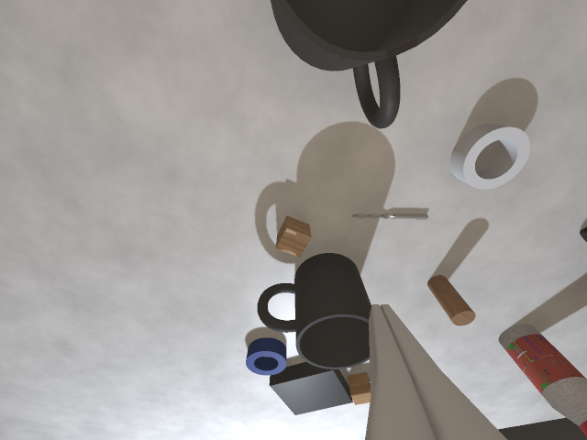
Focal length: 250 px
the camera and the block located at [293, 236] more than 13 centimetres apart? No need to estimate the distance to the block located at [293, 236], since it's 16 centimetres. Yes
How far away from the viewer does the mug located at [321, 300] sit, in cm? Around 15 centimetres
